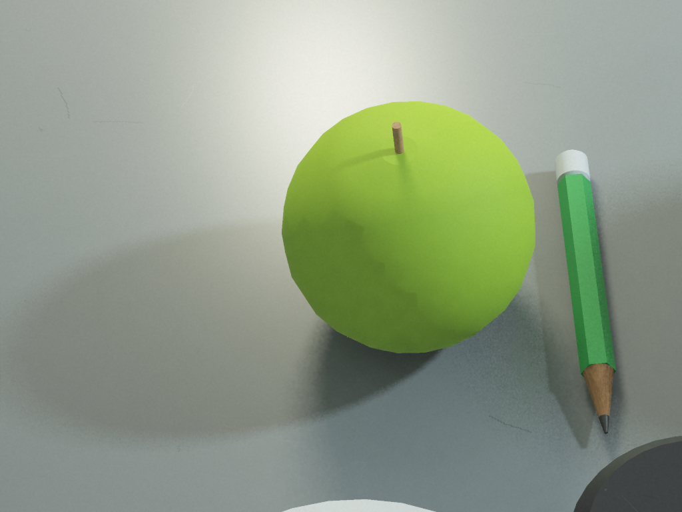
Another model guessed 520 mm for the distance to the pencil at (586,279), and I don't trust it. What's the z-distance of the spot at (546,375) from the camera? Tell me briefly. Around 689 mm.
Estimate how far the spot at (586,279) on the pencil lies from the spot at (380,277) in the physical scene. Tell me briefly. 73 mm or so.
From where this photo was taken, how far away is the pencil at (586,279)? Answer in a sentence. It's roughly 697 mm from the lens.
